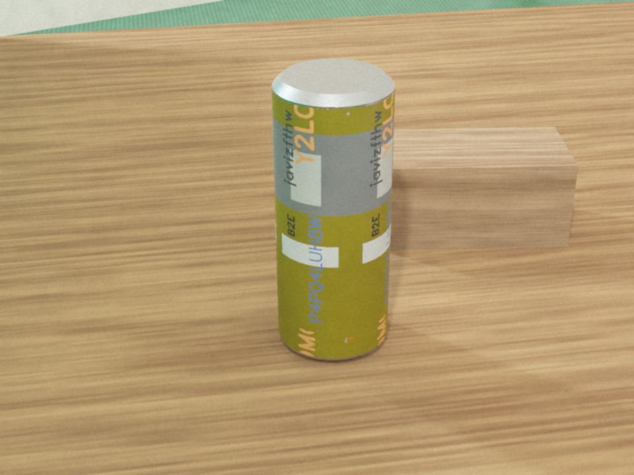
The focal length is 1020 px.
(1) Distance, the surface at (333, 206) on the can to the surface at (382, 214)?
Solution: 2.6cm
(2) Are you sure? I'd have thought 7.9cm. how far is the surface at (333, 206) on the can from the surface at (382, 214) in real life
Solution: 2.6cm
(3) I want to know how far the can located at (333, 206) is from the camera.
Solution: 43.9cm
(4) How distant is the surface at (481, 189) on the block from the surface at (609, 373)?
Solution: 13.2cm
